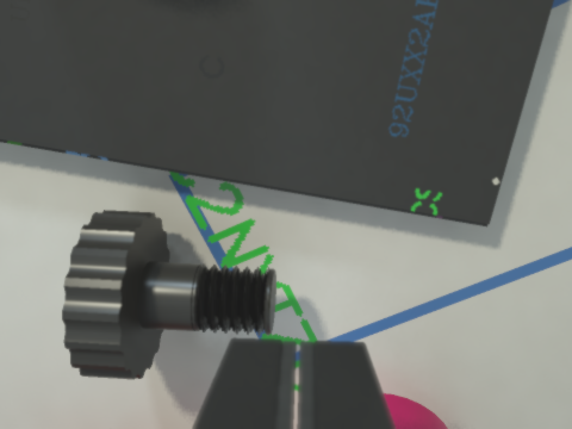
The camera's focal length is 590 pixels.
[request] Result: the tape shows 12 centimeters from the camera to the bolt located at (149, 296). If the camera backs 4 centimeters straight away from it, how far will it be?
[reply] 16 centimeters
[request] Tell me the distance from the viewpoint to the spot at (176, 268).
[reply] around 12.3 centimeters
